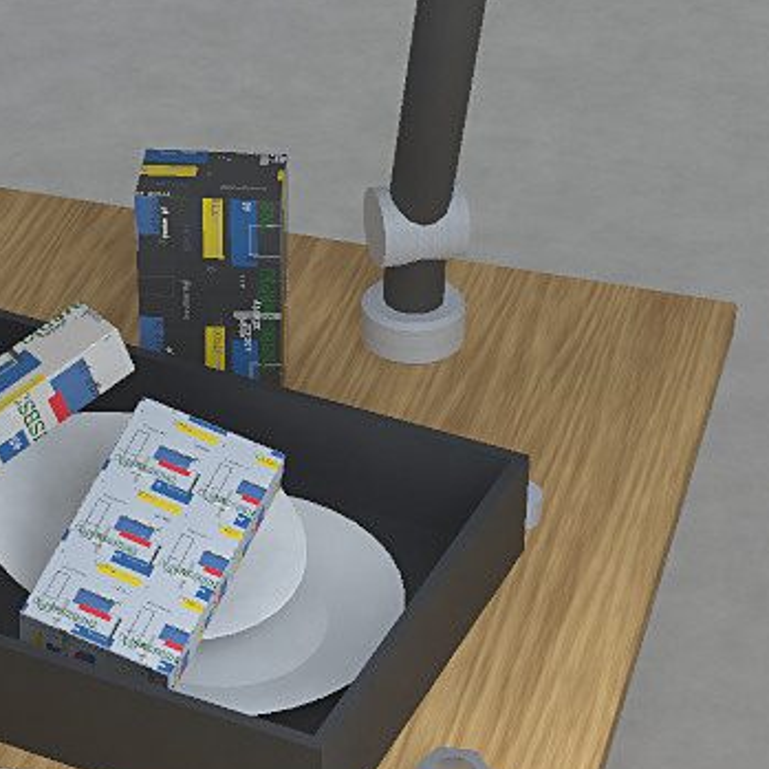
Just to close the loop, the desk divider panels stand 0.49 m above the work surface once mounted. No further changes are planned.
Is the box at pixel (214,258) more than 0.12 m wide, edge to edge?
no
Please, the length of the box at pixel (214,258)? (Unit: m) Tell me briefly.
Around 0.14 m, longest side.
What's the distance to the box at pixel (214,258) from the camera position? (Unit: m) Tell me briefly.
Approximately 1.69 m.
